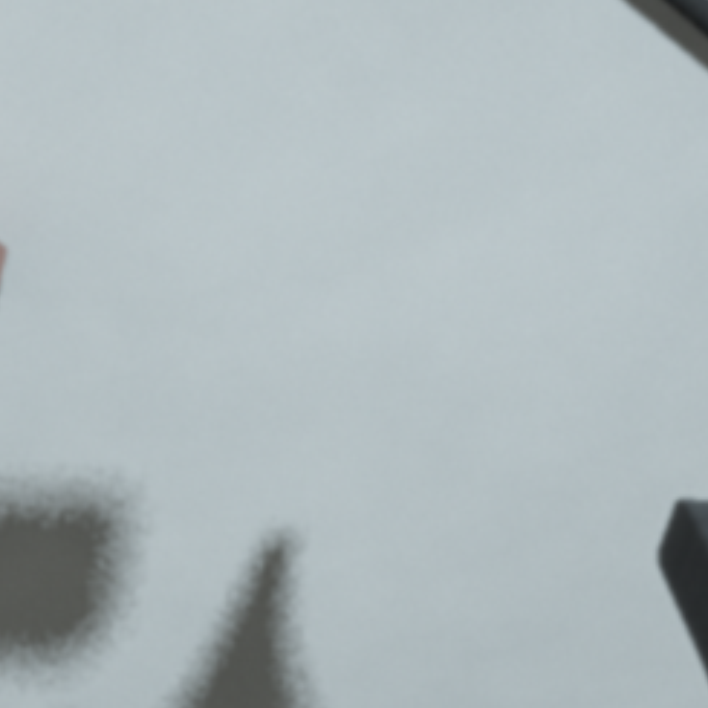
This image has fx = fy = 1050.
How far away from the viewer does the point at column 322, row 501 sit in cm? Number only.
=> 21.5
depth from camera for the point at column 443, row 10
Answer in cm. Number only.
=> 15
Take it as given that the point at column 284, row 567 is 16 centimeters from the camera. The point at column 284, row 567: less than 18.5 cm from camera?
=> Yes
